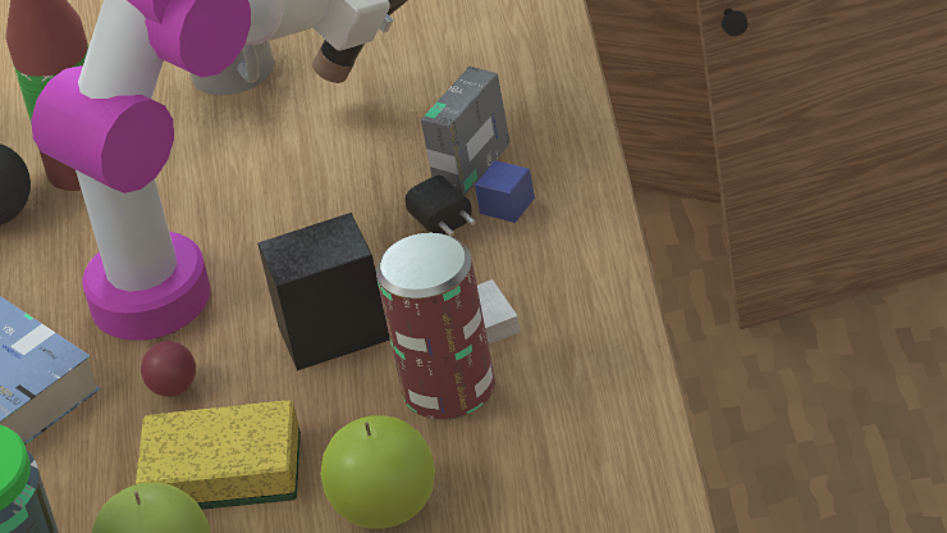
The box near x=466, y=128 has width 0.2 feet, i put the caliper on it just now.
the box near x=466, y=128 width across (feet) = 0.2
